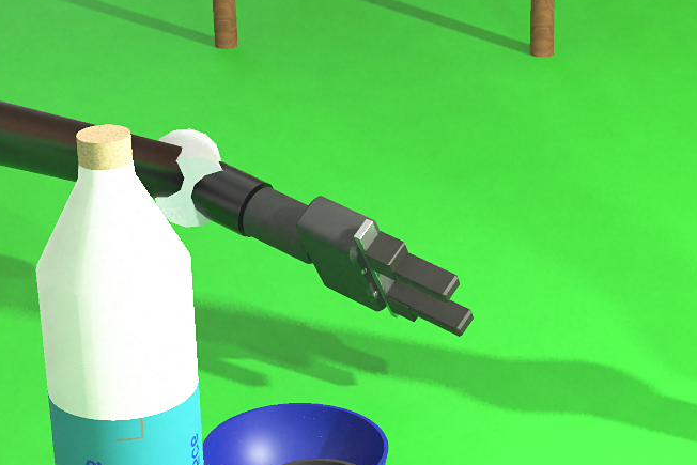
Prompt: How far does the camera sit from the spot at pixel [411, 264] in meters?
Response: The camera sees the spot at pixel [411, 264] at a depth of 1.292 meters.

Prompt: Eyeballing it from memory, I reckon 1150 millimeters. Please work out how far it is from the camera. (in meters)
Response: The z-distance from the camera to the spot at pixel [411, 264] is 1.292 meters.

